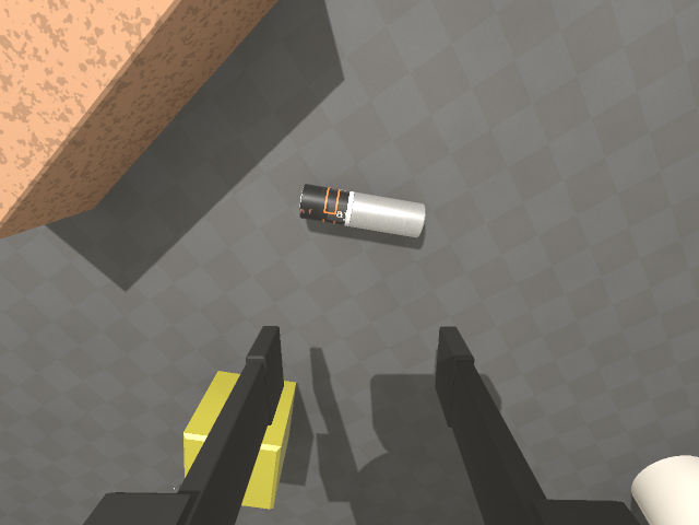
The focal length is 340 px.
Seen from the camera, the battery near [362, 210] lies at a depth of 13.4 centimetres.
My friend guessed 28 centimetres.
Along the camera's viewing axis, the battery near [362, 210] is 13.4 centimetres out.
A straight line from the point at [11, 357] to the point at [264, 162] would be 17.9 centimetres long.
